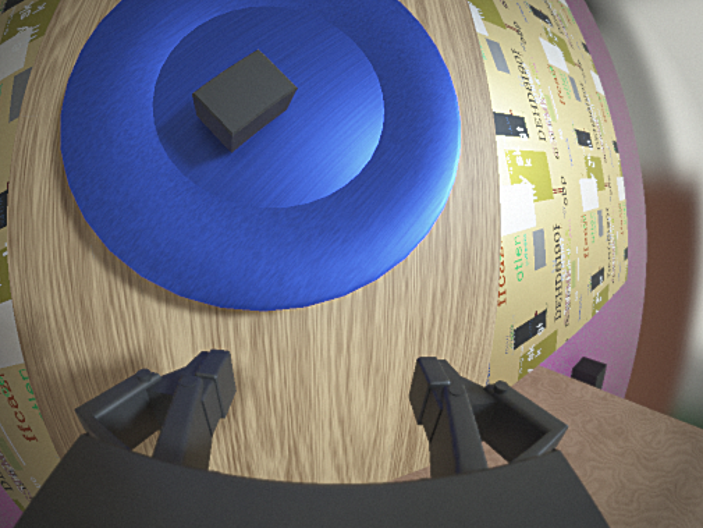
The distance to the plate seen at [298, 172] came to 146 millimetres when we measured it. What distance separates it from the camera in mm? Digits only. 146
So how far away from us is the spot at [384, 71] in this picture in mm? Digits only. 158
